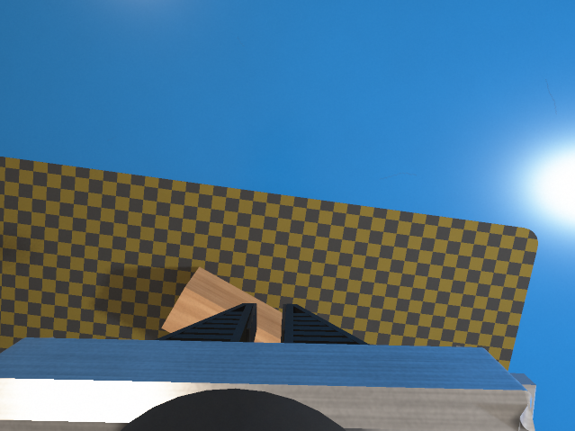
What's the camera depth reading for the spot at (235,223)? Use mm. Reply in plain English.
The spot at (235,223) is at a depth of 262 mm.

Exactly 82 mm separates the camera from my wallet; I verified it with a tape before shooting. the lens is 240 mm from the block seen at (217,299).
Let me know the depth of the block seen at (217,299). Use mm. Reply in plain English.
The camera is separated from the block seen at (217,299) by 240 mm.

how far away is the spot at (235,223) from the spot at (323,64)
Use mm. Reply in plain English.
The segment joining the spot at (323,64) and the spot at (235,223) has a length of 118 mm.

